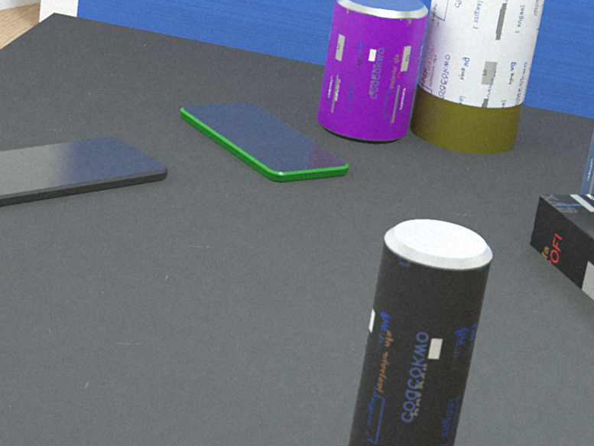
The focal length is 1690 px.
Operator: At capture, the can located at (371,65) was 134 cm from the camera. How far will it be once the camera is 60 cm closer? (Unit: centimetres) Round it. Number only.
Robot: 74
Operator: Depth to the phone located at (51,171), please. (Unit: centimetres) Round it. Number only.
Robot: 119
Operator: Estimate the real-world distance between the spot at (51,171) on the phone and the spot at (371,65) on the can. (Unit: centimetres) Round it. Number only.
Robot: 29
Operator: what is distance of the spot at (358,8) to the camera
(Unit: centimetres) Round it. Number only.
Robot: 133
